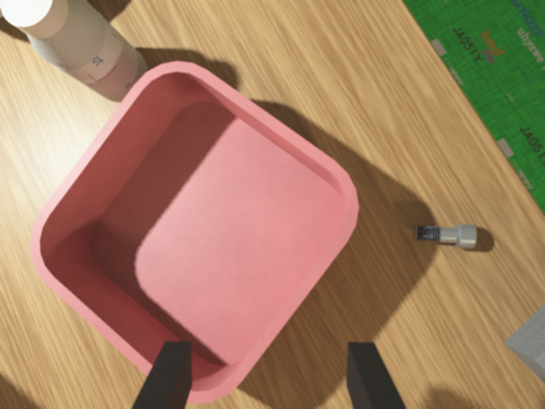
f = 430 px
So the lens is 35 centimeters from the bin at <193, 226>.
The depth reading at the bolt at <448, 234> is 31 centimeters.
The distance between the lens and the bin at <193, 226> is 35 centimeters.
